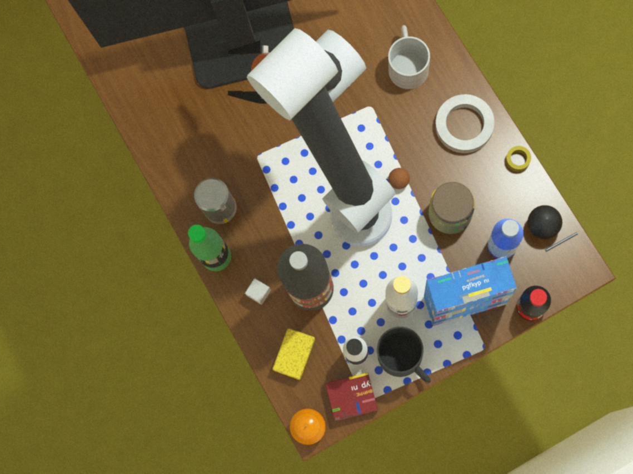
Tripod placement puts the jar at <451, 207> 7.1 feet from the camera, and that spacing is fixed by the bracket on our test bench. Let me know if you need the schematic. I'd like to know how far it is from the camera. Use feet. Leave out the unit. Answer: 7.1
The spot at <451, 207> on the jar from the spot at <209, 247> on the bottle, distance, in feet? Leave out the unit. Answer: 1.5
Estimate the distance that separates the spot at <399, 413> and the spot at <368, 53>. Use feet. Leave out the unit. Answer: 3.7
